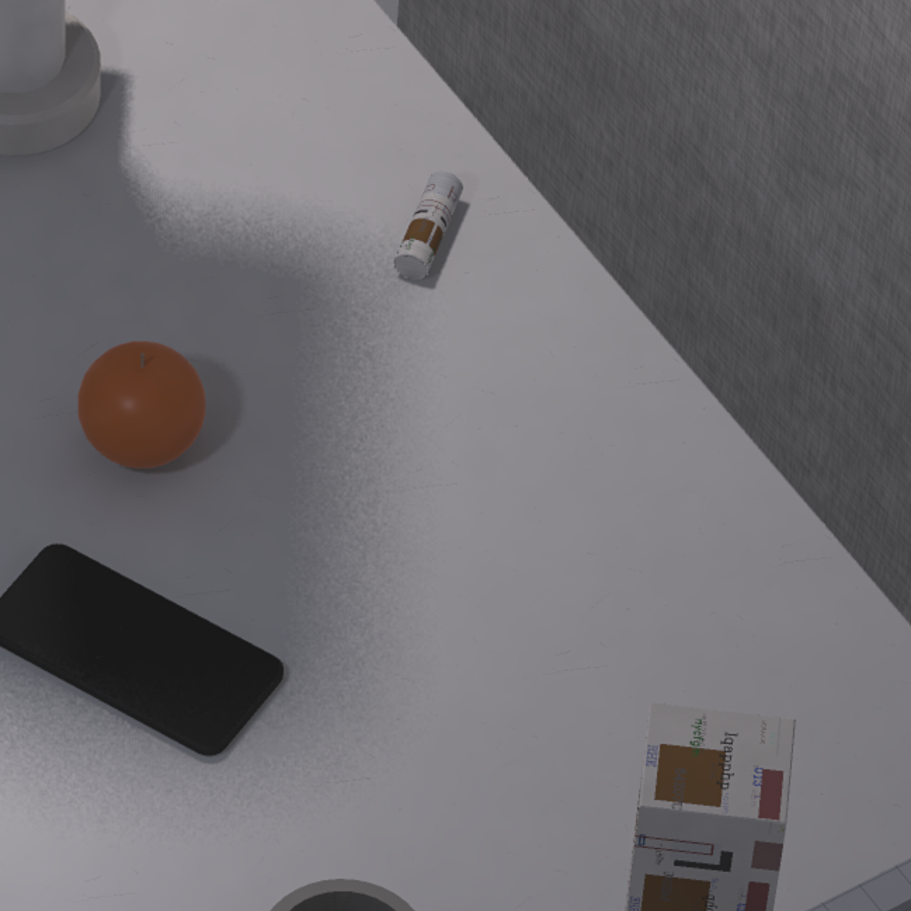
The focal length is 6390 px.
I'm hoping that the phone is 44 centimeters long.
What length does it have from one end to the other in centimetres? It comes to about 16 centimeters.
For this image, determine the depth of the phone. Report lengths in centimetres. Its depth is about 357 centimeters.
